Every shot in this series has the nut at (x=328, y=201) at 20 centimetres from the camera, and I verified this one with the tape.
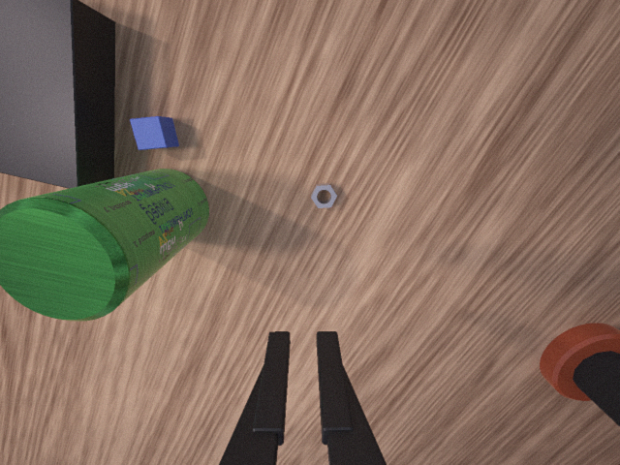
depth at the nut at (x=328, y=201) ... 20 centimetres
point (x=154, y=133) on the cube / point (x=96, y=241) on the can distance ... 10 centimetres
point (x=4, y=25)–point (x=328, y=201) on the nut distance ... 20 centimetres
